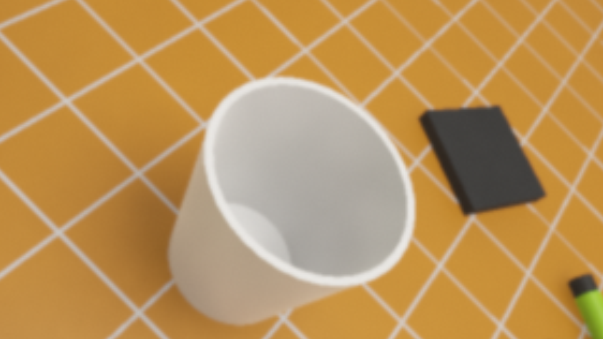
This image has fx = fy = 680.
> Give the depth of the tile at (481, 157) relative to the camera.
0.437 m
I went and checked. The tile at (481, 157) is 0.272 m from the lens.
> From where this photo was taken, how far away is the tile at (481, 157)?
0.272 m
